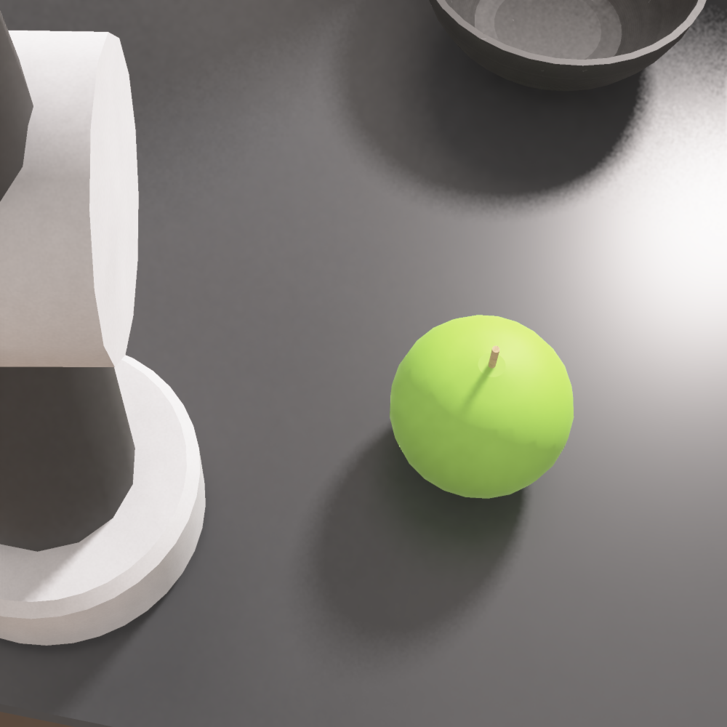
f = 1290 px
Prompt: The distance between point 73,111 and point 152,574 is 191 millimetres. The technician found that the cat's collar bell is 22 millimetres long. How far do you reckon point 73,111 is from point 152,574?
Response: Based on your figure, 191 millimetres.

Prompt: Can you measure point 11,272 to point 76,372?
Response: Straight line: 76 millimetres.

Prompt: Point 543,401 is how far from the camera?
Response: 419 millimetres from the camera.

